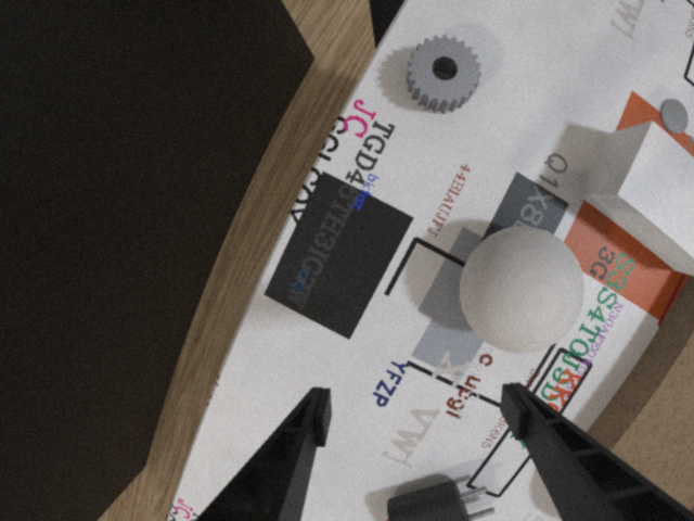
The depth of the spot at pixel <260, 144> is 107.3 centimetres.
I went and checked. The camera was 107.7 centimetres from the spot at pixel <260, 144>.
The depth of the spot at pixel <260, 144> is 107.7 centimetres.
